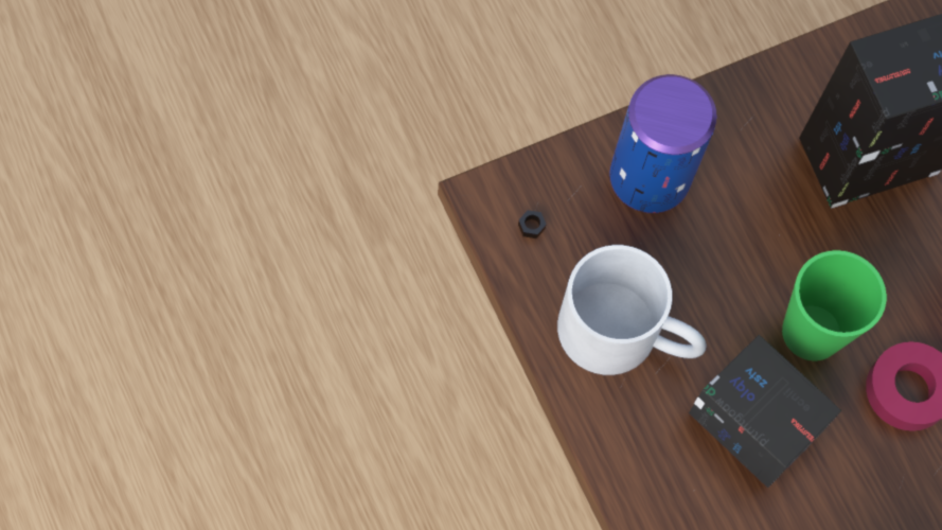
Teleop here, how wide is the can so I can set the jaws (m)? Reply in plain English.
The physical width of the can comes out to 0.06 metres.

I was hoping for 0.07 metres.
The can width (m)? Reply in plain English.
The can measures 0.06 metres across.

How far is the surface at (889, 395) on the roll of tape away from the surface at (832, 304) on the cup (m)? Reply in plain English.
Taking depth into account, the surface at (889, 395) on the roll of tape and the surface at (832, 304) on the cup are 0.08 metres apart.

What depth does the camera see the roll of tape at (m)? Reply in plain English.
Measured from the camera, the roll of tape is 1.34 metres away.

